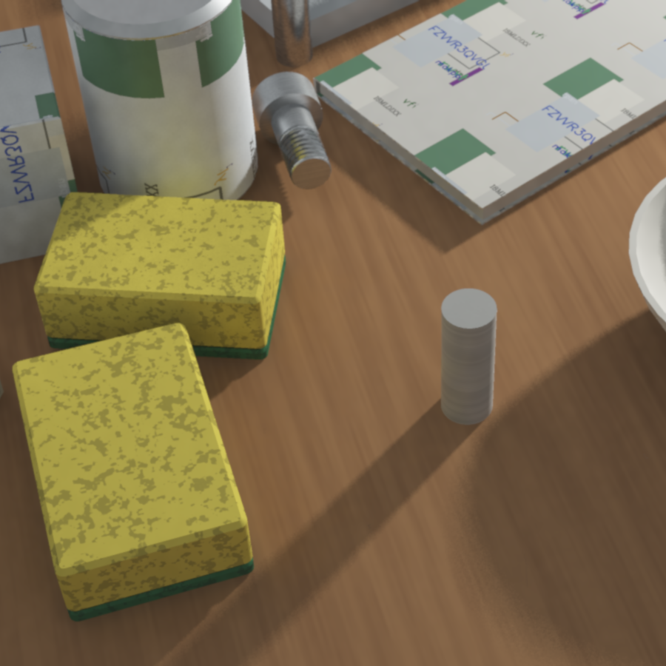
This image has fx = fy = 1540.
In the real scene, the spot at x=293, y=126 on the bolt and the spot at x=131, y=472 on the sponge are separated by 8.3 inches, point to point.
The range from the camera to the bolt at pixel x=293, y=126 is 28 inches.
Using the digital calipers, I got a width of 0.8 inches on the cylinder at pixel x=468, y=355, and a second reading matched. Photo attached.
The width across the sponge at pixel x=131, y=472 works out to 2.7 inches.
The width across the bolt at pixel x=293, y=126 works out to 1 inch.
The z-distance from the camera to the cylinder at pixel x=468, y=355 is 22.8 inches.
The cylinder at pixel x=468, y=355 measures 0.8 inches across.
